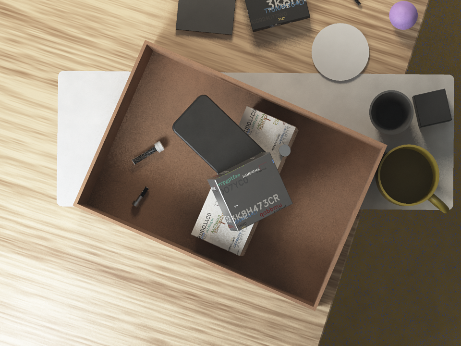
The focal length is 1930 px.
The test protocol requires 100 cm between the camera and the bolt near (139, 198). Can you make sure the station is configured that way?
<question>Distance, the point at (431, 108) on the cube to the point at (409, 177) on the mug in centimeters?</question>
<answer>11 cm</answer>
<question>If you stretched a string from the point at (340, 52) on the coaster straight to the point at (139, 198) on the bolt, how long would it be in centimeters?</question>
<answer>37 cm</answer>
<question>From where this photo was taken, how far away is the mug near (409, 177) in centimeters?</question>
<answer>289 cm</answer>
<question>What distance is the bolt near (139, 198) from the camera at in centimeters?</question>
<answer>288 cm</answer>
